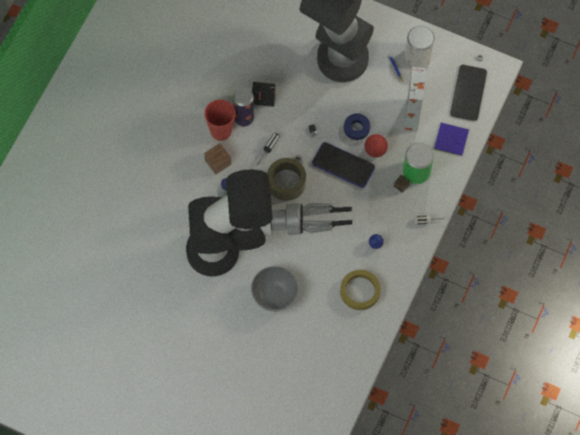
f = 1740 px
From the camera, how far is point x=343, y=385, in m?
4.38 m

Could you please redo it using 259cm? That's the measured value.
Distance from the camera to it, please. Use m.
2.59 m

